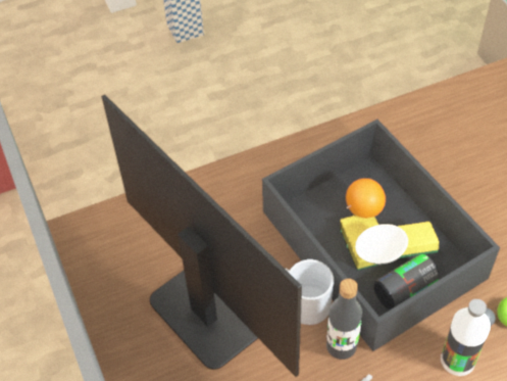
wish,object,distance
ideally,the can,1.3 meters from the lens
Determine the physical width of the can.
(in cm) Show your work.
Distance ≈ 172.8 cm
Edges: (398, 268), (415, 295)
Apparent span = √((415 − 398)² + (295 − 268)²) = 32 px
Focal length ≈ 870 px
Real span = distance × apparent span / focal length = 172.8 × 32 / 870 = 6.4 cm
